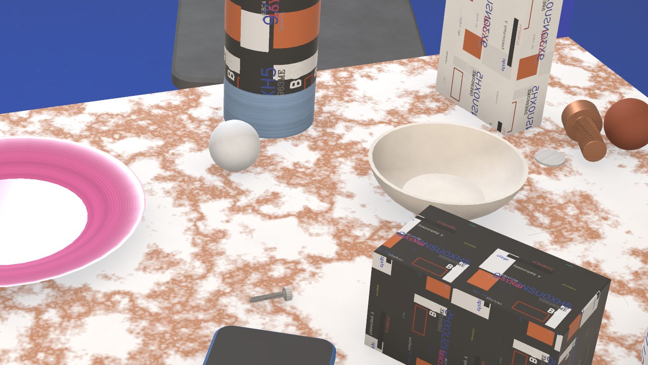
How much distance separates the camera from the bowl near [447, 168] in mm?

921 mm.

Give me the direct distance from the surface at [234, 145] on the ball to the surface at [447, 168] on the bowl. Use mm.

169 mm.

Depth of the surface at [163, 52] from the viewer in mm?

3028 mm.

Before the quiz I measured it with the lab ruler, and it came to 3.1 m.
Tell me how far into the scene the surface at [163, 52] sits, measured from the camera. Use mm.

3100 mm.

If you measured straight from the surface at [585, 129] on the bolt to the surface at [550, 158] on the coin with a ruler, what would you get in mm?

38 mm.

